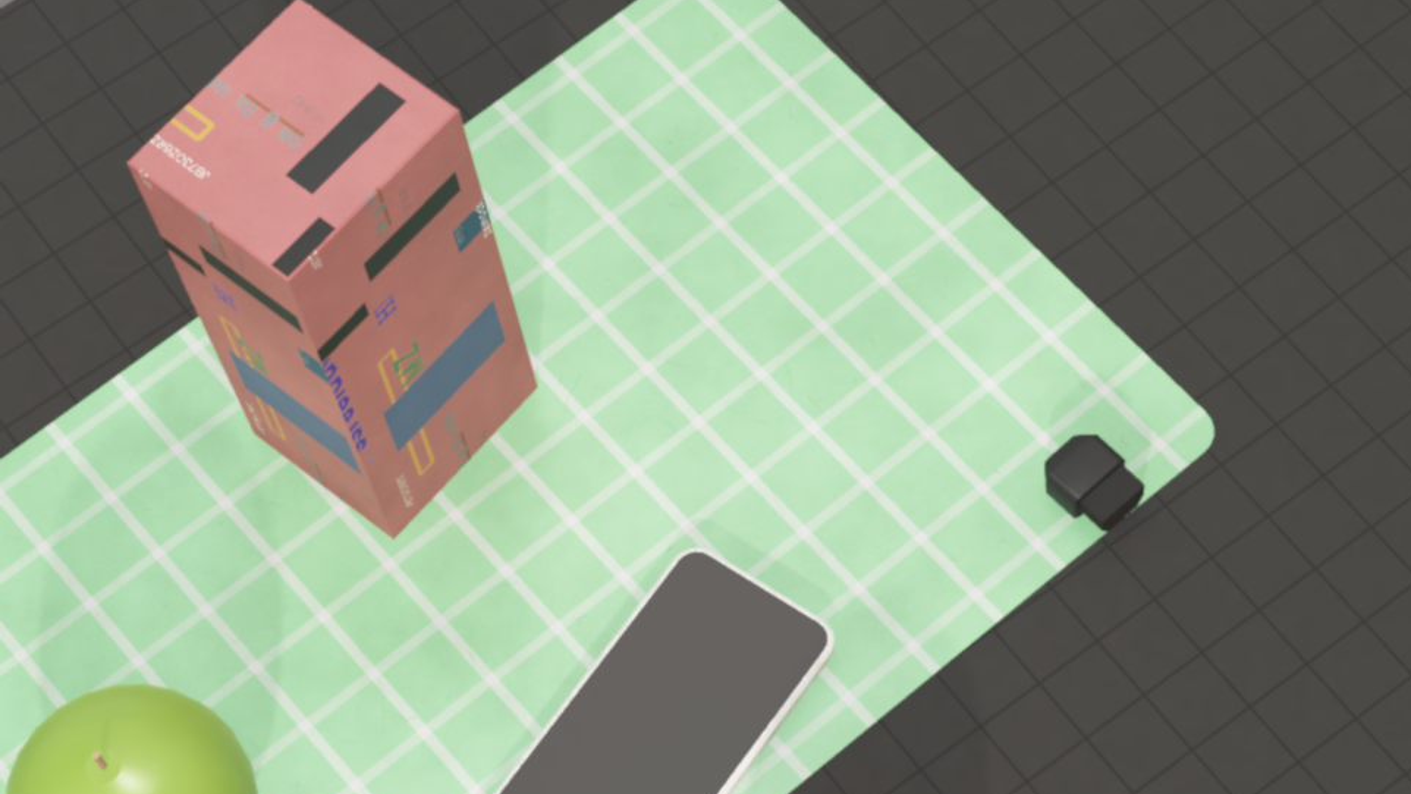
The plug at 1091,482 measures 3.5 cm across.
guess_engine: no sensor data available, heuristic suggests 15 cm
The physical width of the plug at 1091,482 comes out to 3.5 cm.
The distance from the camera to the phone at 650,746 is 115.1 cm.
